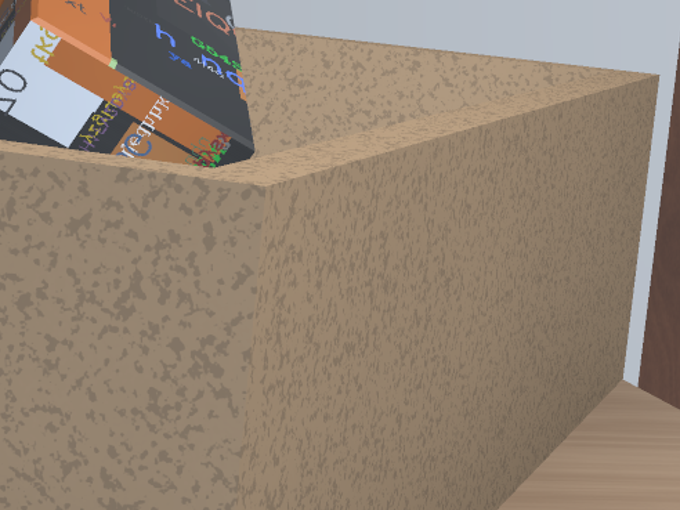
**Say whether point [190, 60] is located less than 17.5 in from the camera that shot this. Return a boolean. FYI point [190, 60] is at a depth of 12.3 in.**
True

